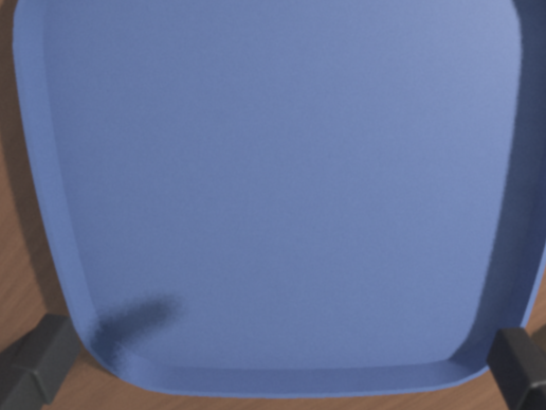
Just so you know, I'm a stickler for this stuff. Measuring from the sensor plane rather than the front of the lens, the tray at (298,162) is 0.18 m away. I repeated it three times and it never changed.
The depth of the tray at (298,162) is 0.18 m.
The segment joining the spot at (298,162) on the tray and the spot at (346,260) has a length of 0.05 m.
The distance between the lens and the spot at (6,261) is 0.21 m.
